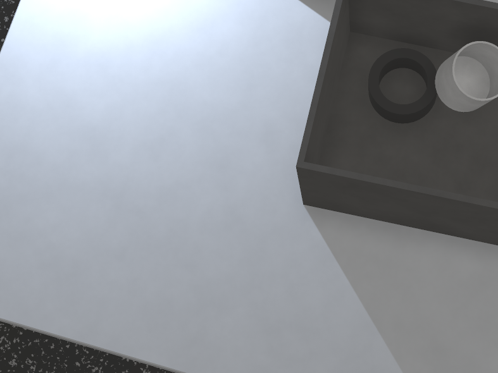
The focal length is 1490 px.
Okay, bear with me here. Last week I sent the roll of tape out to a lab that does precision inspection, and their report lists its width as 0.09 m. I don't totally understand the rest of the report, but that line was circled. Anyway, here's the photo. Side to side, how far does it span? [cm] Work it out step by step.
Real size = 9.0 cm (from the question)
So the width is 9.0 cm.
